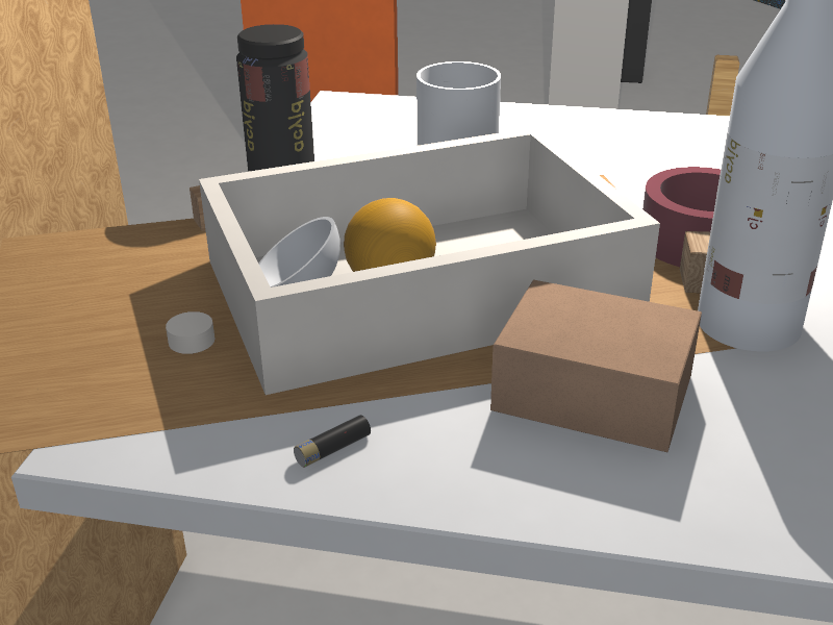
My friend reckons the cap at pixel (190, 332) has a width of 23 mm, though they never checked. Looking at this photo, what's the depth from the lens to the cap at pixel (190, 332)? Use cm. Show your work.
Actual size ≈ 3.2 cm
Opposite edges: (168, 336), (212, 329)
Size in pixels = √((212 - 168)² + (336 - 329)²) = 45 px
Focal length ≈ 1010 px
Distance = focal length × actual size / size in pixels = 1010 × 3.2 / 45 = 71.8 cm
